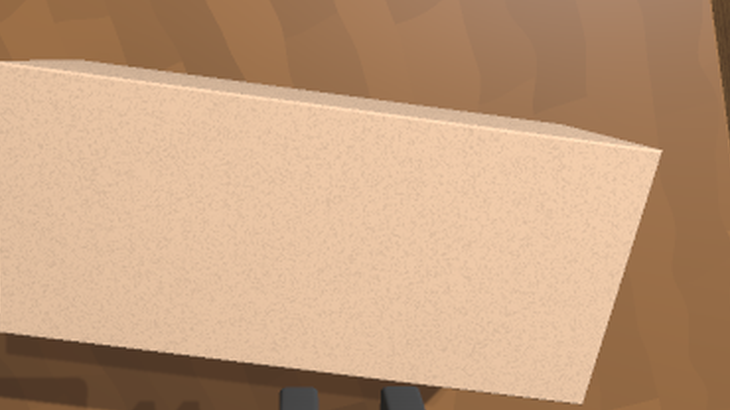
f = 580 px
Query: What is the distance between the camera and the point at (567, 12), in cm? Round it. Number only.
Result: 26
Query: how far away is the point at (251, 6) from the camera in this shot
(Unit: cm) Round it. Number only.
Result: 24
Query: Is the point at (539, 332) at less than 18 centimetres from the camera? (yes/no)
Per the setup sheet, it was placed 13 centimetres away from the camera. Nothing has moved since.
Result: Yes.
